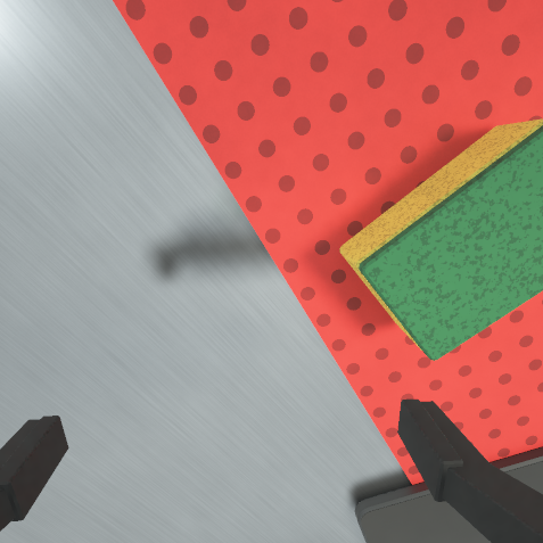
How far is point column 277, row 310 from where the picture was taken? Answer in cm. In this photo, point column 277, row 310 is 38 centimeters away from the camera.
38 cm
